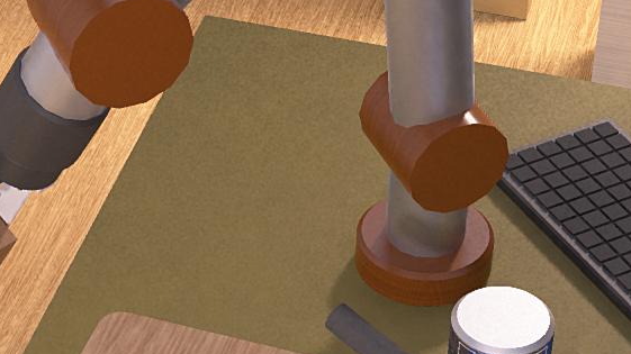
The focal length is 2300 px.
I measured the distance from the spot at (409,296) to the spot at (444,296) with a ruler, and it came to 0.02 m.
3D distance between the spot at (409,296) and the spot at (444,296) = 0.02 m
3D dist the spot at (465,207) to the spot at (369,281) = 0.08 m
